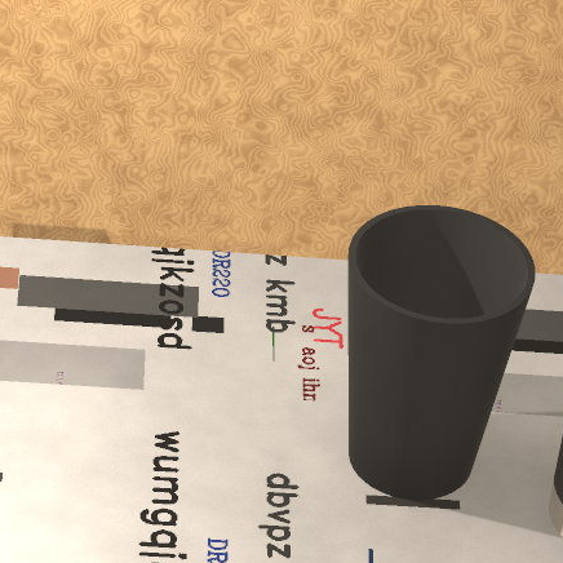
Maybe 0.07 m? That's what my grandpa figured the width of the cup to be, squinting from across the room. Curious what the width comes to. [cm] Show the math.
Distance ≈ 118.8 cm
Opposite edges: (349, 352), (510, 352)
Apparent span = 510 - 349 = 161 px
Focal length ≈ 2970 px
True span = distance · apparent span / focal length = 118.8 · 161 / 2970 = 6.4 cm
